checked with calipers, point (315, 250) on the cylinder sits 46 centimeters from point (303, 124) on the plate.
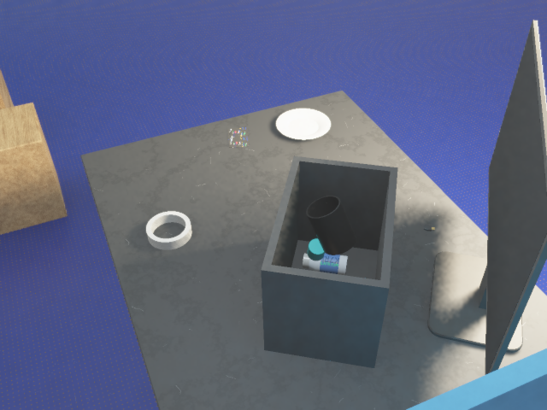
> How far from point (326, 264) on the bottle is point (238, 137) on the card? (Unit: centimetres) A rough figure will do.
44 centimeters
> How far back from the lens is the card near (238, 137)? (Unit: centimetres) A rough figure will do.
132 centimeters
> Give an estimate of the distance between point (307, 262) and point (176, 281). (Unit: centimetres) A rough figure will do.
23 centimeters
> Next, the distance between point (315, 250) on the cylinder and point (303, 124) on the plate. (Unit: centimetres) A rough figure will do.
46 centimeters
